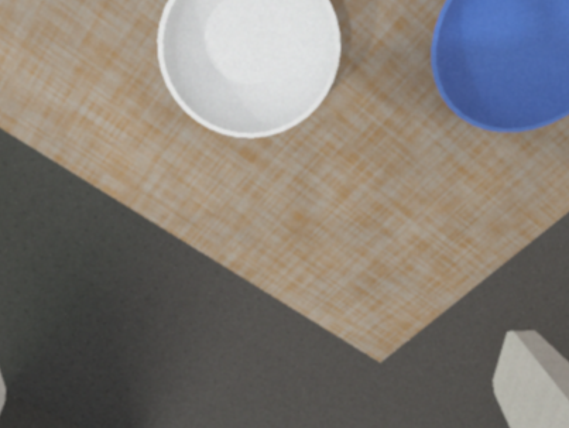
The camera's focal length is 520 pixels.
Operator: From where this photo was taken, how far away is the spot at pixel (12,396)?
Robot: approx. 176 centimetres
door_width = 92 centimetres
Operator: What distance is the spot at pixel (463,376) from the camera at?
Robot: approx. 181.2 centimetres
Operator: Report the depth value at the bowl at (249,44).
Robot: approx. 35 centimetres
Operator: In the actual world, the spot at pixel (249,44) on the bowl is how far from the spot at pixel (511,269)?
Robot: approx. 144.4 centimetres
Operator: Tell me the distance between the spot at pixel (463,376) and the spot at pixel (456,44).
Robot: approx. 167.3 centimetres
